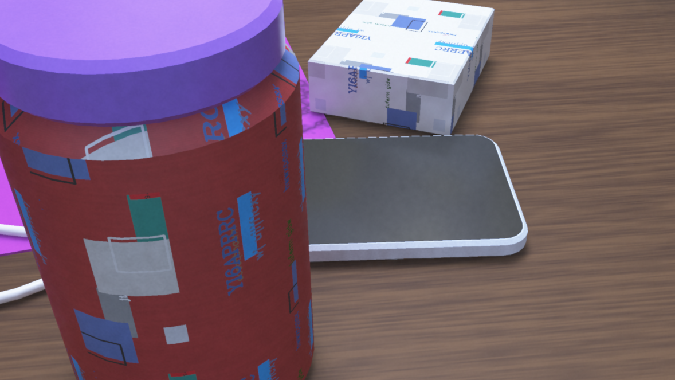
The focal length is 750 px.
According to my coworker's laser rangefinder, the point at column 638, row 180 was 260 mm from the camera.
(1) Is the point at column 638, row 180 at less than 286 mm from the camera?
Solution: yes
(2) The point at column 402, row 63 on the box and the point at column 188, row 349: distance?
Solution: roughly 162 mm
